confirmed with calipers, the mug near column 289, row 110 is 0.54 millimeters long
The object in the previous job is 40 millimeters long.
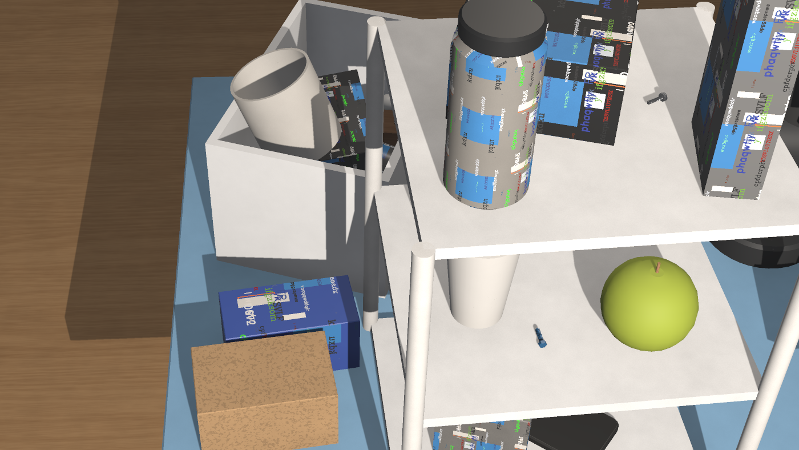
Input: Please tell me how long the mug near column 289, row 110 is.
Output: 0.54 millimeters can't be right. It looks like about 129 millimeters.
